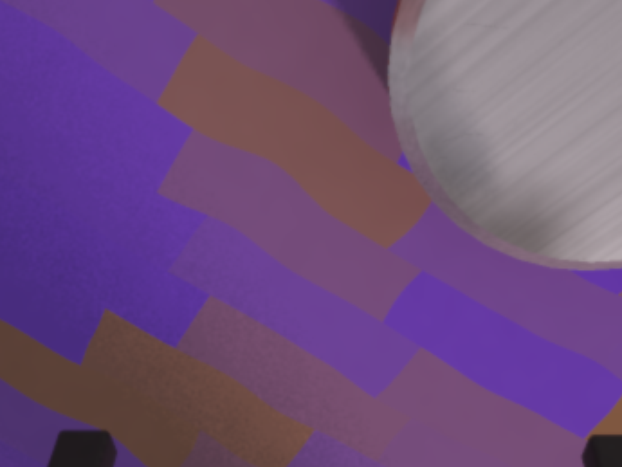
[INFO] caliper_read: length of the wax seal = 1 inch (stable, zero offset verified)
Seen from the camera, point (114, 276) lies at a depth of 8.1 inches.
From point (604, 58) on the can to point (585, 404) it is 4.4 inches.
